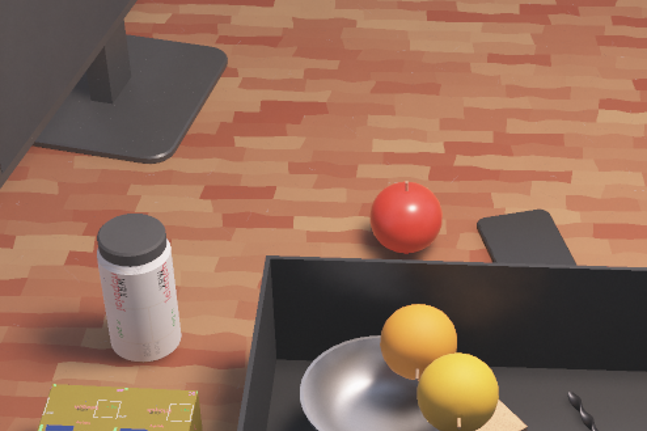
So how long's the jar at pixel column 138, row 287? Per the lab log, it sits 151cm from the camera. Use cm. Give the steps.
Distance from the camera = 151.0 cm (given)
Opposite edges: (129, 213), (147, 360)
Span in the image = sqrt((147 - 129)**2 + (360 - 213)**2) = 148 px
Focal length ~ 1510 px
Real span = distance from the camera * span in the image / focal length = 151.0 * 148 / 1510 = 14.8 cm
